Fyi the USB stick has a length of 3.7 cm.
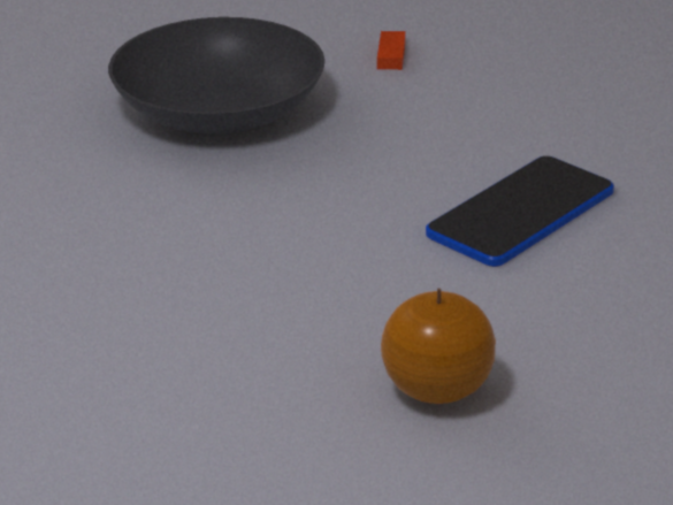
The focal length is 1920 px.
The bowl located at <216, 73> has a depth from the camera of 156 cm.
